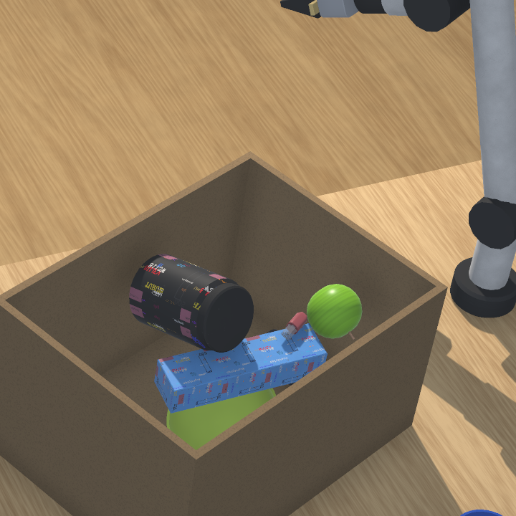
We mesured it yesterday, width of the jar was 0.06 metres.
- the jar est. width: 0.06 metres.
